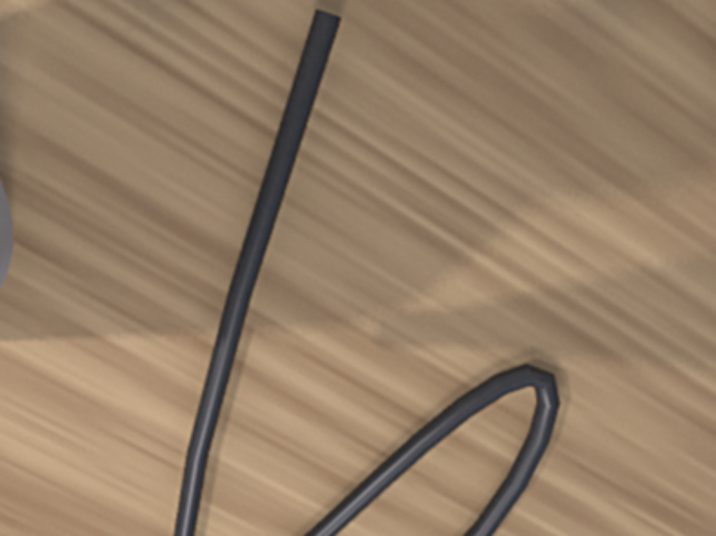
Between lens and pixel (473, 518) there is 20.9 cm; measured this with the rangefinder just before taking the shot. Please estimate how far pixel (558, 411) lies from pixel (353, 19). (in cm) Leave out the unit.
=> 10.4
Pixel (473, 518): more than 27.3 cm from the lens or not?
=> no
